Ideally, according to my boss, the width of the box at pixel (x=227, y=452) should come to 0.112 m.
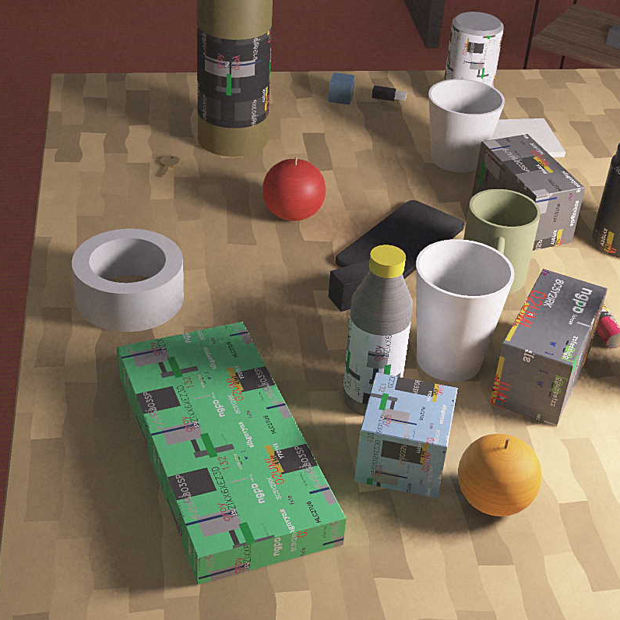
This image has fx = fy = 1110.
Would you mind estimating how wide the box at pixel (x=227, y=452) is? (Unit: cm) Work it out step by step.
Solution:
Depth ≈ 94.5 cm
Endpoints: (156, 473), (294, 421)
Size in pixels = sqrt((294 - 156)^2 + (473 - 421)^2) = 147 px
Real size = depth * size in pixels / focal length = 94.5 * 147 / 1110 = 12.5 cm
